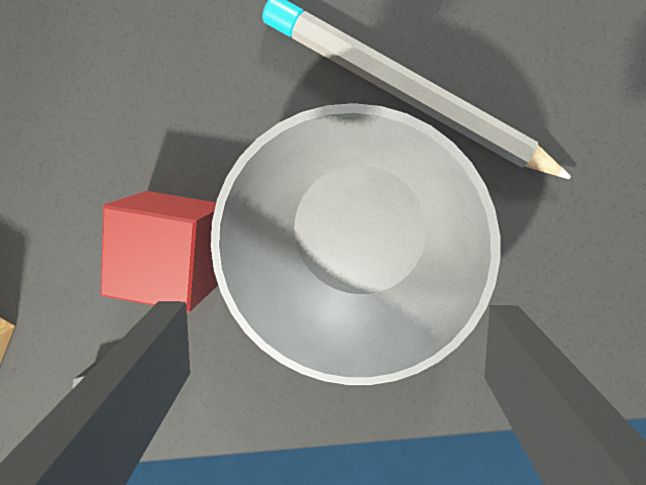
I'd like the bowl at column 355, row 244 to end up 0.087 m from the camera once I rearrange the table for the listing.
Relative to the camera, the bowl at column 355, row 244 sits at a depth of 0.226 m.
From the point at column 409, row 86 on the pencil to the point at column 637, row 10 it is 0.085 m.
